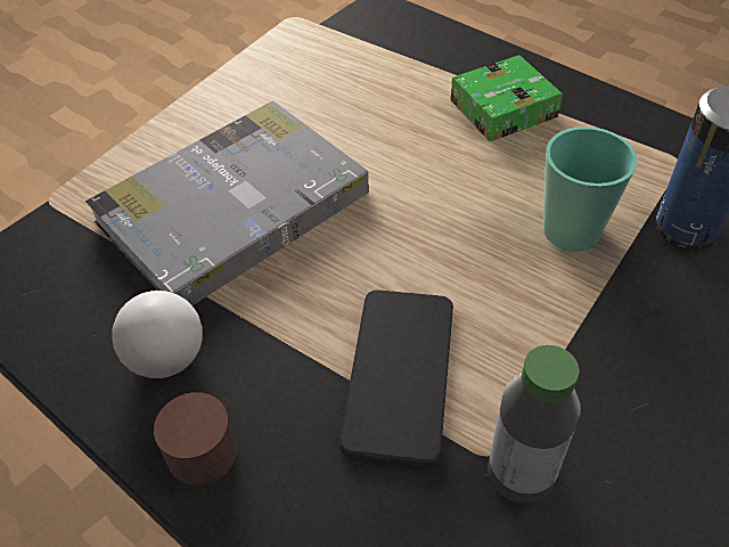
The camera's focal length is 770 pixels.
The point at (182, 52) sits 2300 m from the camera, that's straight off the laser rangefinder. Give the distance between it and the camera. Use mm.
That 2300 m doesn't fit this picture. I'd estimate 2291 mm.
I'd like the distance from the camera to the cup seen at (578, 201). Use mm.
About 598 mm.
